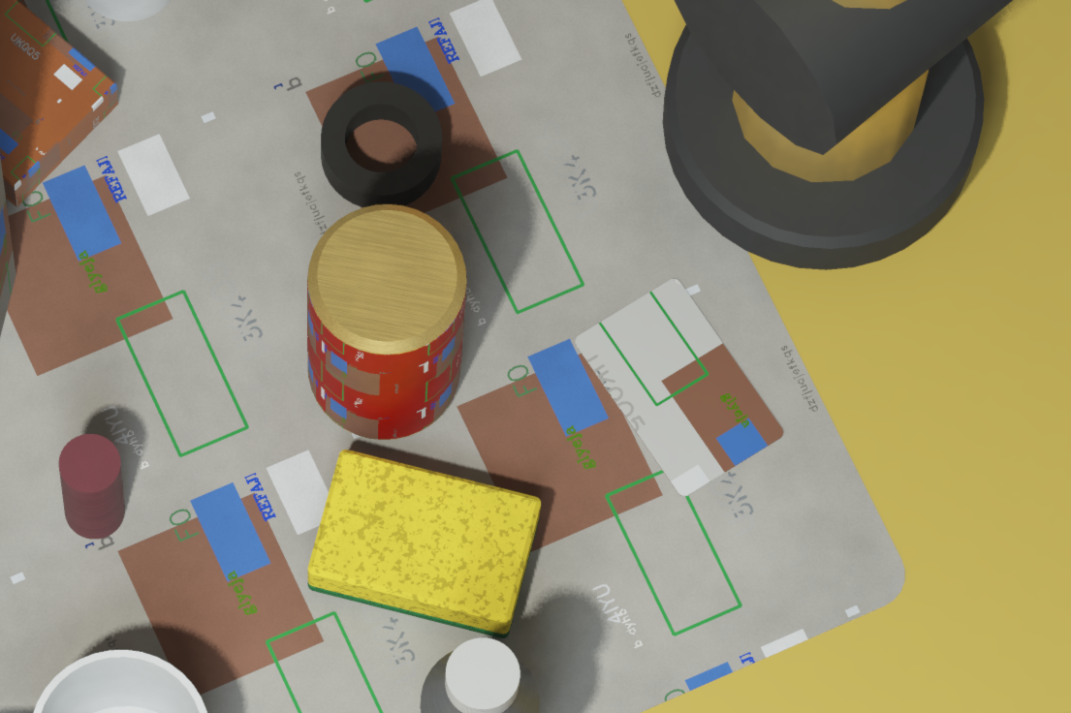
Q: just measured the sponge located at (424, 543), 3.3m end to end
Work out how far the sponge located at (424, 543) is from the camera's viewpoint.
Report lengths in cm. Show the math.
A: 3.3m can't be right, so I'll go by the picture.
Physical span ≈ 8.9 cm
Edges: (322, 518), (525, 569)
Span in pixels = √((525 - 322)² + (569 - 518)²) = 209 px
Focal length ≈ 6200 px
Distance from the camera = focal length · physical span / span in pixels = 6200 · 8.9 / 209 = 264.0 cm
